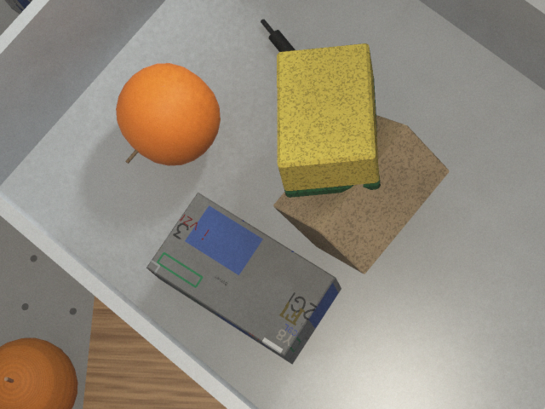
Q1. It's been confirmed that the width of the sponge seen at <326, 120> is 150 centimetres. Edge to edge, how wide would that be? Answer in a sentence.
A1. 150 centimetres can't be right. It looks like about 6 centimetres.

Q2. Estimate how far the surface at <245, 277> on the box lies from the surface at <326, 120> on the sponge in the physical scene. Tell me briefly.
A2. 11.6 centimetres or so.

